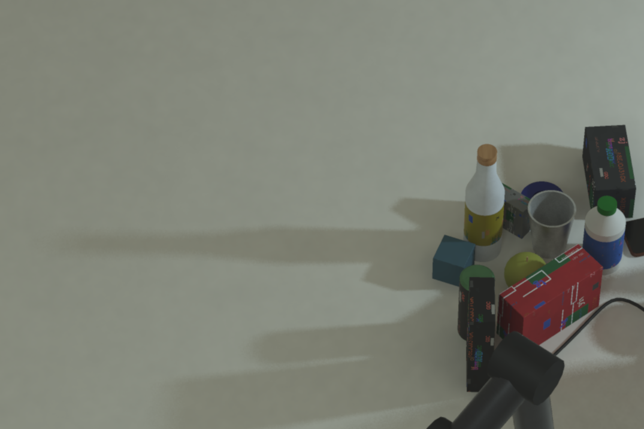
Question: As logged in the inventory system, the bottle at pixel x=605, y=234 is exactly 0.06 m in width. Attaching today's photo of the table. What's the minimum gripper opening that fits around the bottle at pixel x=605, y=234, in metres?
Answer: 0.06 m

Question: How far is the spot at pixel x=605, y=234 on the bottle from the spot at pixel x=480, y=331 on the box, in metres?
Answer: 0.29 m

